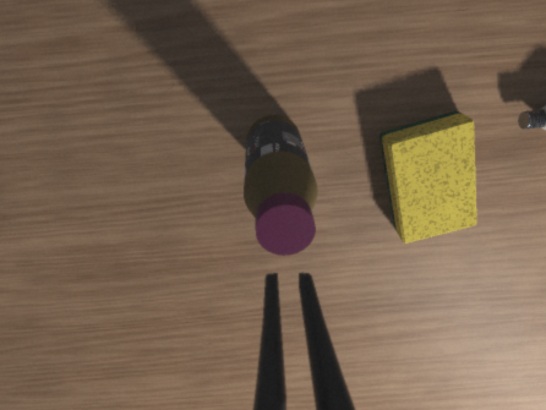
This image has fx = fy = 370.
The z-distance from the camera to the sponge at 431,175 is 0.291 meters.
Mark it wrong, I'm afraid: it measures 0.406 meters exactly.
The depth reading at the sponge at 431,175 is 0.406 meters.
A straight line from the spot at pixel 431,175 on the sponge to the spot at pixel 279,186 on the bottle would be 0.218 meters long.
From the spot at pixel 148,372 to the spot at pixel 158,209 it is 0.309 meters.
